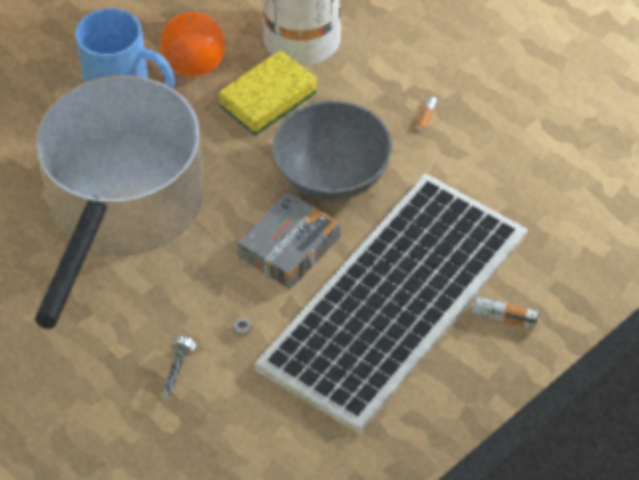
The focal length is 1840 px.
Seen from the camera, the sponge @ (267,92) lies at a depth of 2.03 m.
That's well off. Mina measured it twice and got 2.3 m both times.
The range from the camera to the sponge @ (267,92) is 2.3 m.
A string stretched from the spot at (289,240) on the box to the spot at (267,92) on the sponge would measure 0.23 m.
